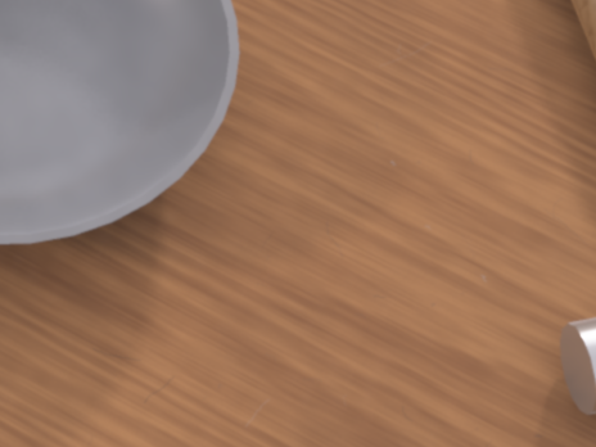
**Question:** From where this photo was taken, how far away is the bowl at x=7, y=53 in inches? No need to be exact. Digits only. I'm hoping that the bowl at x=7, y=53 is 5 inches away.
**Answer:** 25

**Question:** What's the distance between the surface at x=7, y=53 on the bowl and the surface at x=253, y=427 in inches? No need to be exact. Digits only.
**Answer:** 6

